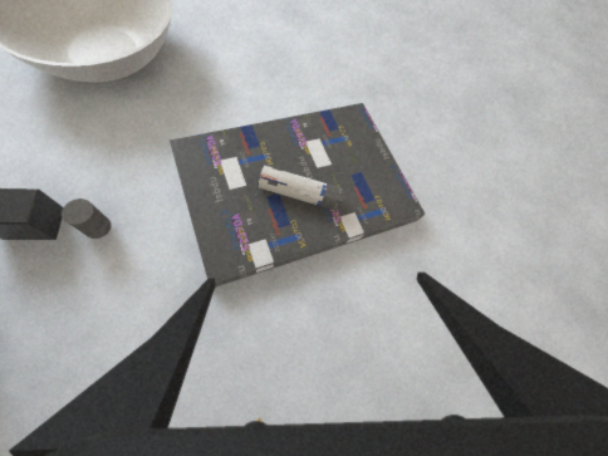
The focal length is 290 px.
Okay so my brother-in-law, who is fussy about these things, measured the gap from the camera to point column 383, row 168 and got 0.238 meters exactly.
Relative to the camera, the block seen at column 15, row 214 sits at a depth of 0.16 meters.
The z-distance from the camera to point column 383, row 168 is 0.238 meters.
